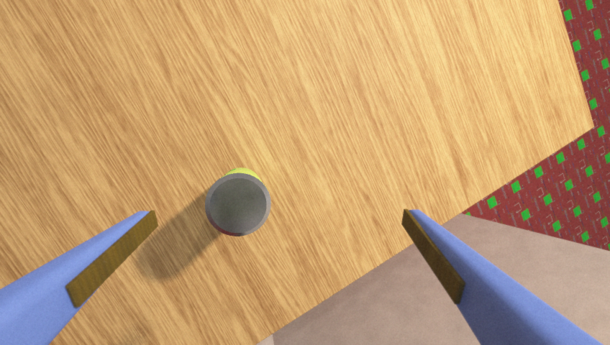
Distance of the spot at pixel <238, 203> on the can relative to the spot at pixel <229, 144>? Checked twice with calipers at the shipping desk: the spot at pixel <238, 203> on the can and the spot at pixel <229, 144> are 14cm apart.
No need to estimate: it's 14cm.

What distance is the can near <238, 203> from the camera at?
The camera is 19.7cm from the can near <238, 203>.

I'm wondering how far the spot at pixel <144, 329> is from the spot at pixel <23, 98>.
29.1cm

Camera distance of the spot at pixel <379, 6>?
The camera is 35.3cm from the spot at pixel <379, 6>.

